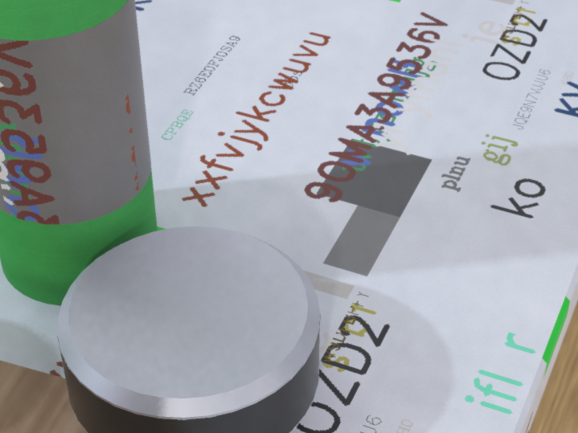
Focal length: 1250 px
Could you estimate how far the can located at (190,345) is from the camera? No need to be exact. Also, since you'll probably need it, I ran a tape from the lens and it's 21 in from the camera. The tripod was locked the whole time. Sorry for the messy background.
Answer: 21 in
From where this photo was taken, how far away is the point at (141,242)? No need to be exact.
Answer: 23 in
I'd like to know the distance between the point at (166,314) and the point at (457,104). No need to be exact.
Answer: 11 in
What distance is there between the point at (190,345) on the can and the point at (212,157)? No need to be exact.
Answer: 8 in
